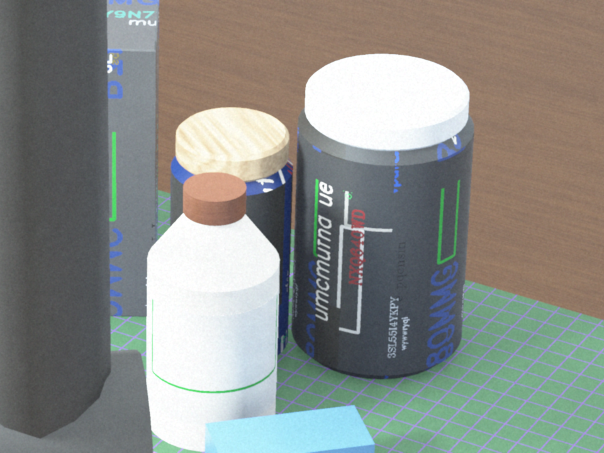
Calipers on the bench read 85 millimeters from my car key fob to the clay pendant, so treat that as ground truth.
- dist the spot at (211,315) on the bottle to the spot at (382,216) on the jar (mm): 106
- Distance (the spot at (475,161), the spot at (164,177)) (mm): 333
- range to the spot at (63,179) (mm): 1103
